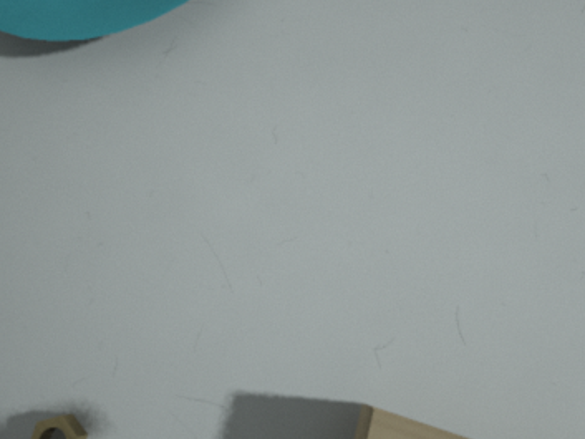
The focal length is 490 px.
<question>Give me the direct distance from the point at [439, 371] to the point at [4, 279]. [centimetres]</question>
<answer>16 cm</answer>
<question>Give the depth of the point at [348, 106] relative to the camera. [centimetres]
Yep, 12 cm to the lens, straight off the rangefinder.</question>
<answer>12 cm</answer>
